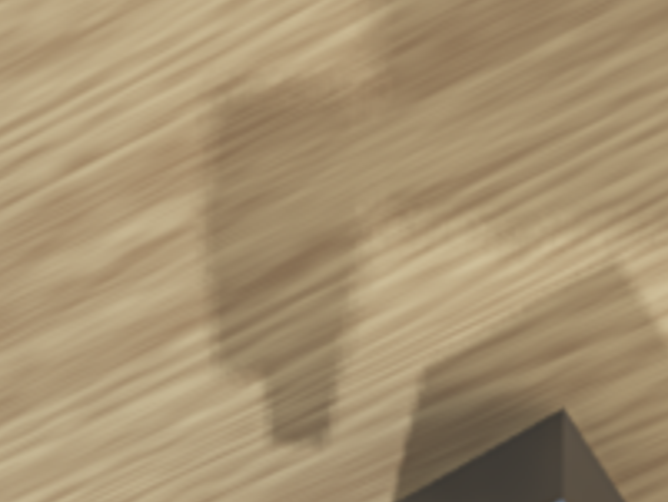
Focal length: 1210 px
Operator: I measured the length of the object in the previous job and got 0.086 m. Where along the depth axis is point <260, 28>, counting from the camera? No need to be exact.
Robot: 0.21 m
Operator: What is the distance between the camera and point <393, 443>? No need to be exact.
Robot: 0.22 m
